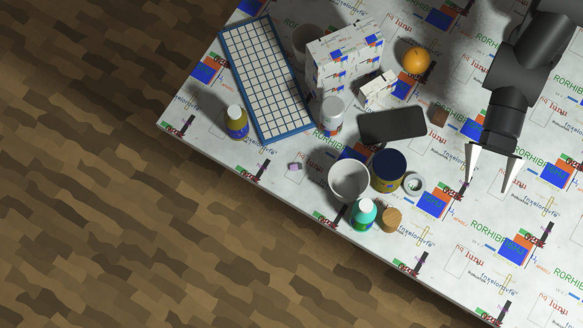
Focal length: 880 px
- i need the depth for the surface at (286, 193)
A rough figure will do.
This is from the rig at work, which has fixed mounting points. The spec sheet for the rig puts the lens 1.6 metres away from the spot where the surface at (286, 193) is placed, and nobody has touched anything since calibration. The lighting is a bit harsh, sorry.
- 1.6 metres
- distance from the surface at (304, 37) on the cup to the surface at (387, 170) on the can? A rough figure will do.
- 0.3 metres
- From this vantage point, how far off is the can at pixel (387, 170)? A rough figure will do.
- 1.5 metres
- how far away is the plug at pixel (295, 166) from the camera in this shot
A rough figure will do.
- 1.6 metres
